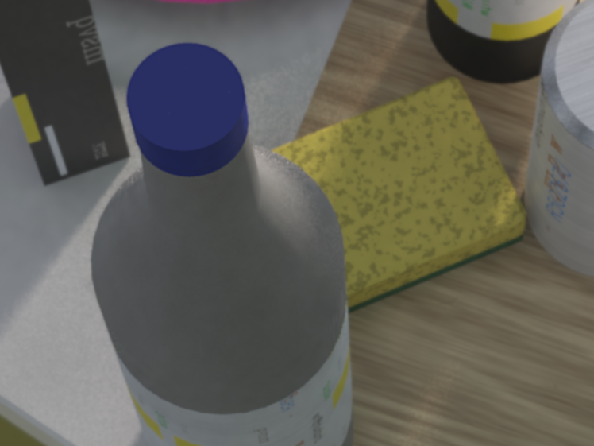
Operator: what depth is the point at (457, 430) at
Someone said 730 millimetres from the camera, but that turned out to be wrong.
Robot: 856 millimetres
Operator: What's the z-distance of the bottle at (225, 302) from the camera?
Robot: 649 millimetres
